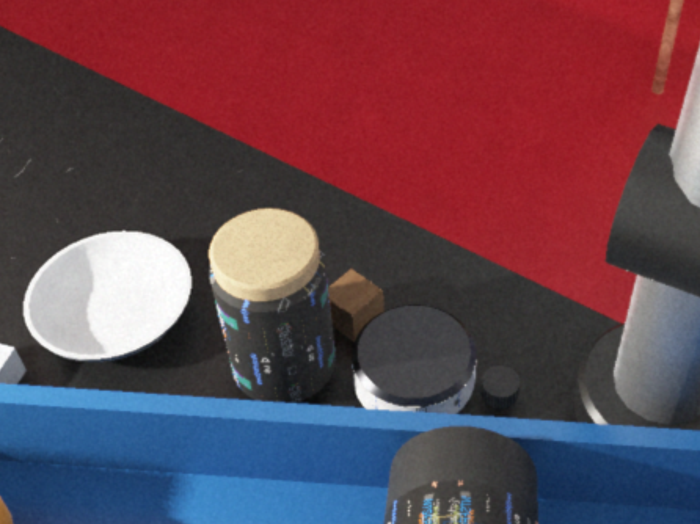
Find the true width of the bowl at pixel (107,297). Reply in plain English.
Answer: The bowl at pixel (107,297) has a width of 116 mm.
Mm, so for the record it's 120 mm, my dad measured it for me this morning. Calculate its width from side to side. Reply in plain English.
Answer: The width across the bowl at pixel (107,297) works out to 120 mm.
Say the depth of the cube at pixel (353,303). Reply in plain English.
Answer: The distance between the lens and the cube at pixel (353,303) is 731 mm.
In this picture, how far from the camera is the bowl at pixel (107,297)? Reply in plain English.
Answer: The depth of the bowl at pixel (107,297) is 771 mm.
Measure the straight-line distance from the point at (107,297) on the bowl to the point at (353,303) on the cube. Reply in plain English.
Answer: A string stretched from the point at (107,297) on the bowl to the point at (353,303) on the cube would measure 198 mm.
